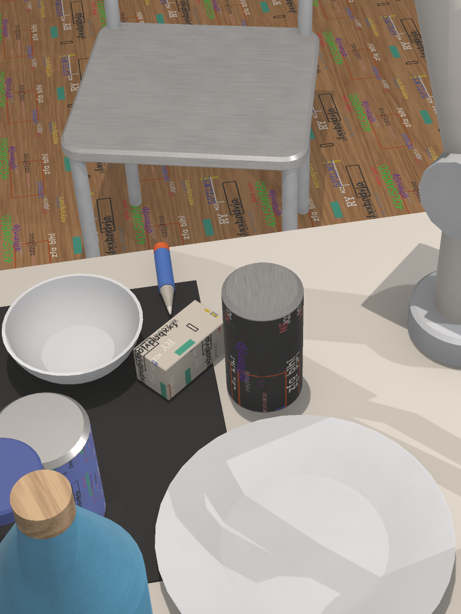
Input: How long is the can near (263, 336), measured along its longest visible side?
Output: About 132 mm.
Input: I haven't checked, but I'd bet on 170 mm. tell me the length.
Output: About 132 mm.
